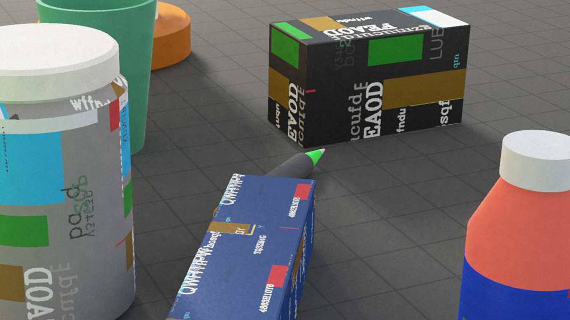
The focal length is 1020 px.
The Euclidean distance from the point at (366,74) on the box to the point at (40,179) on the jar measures 31.7 centimeters.
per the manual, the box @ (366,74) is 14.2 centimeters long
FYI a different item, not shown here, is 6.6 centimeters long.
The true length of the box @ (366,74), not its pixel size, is 14.2 centimeters.
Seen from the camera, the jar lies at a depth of 43.3 centimeters.
